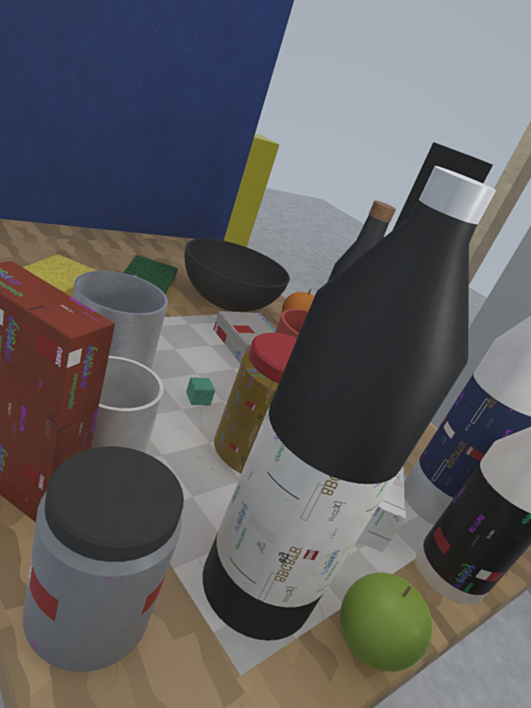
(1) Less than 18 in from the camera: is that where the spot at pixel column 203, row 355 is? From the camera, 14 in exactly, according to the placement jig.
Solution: Yep.
